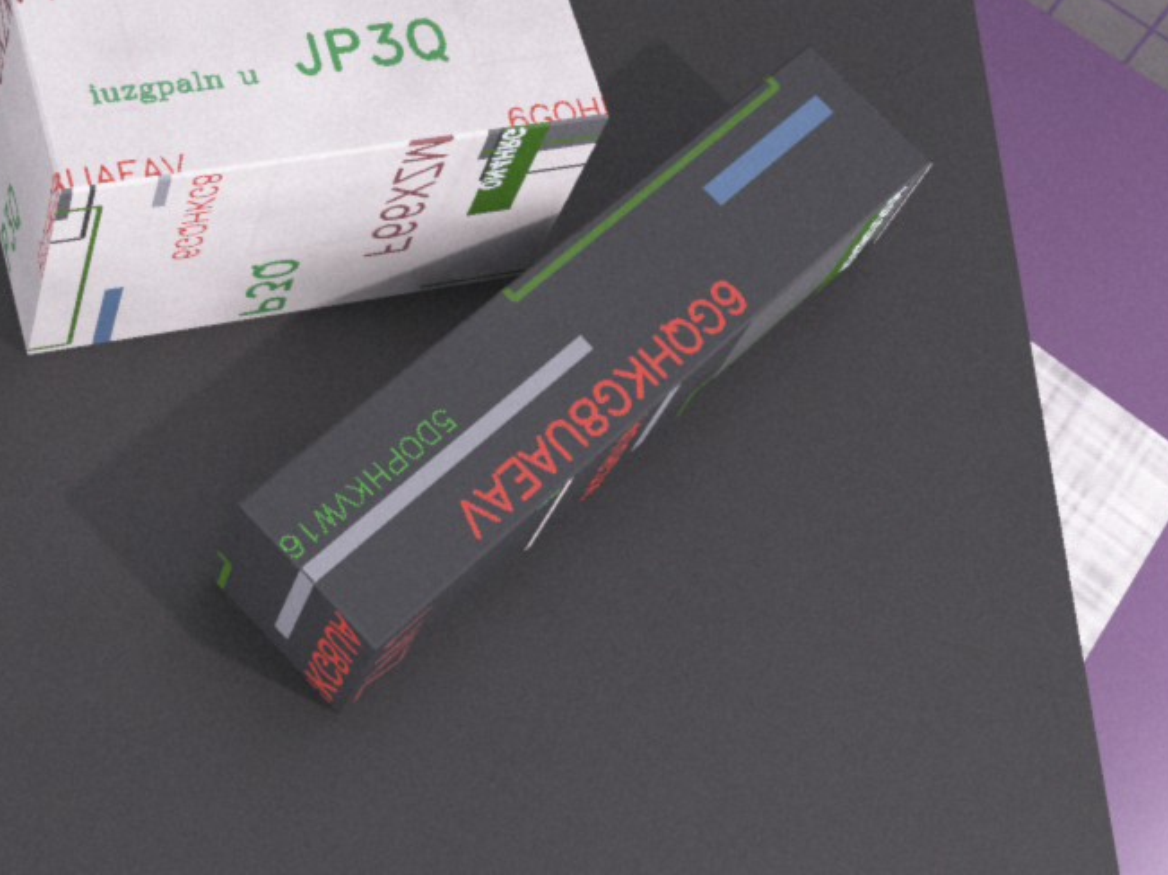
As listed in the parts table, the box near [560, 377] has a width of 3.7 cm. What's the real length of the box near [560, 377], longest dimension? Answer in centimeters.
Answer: roughly 14.7 centimeters
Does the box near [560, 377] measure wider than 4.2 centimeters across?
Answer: no
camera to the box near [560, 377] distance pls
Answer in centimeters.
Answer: roughly 46.5 centimeters
